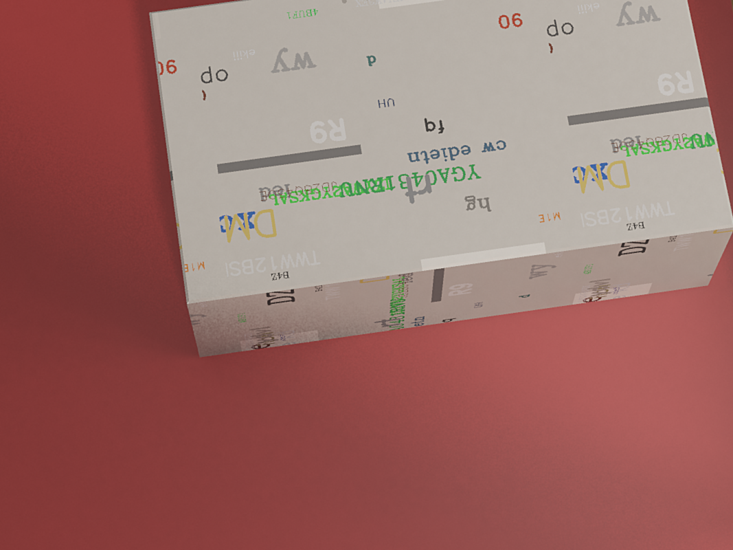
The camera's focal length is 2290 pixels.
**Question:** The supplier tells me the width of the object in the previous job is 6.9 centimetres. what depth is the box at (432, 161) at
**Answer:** It's roughly 70.9 centimetres from the lens.

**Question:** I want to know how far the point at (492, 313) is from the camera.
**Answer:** Roughly 75.2 centimetres.

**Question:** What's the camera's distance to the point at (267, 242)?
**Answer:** That's 70 centimetres.

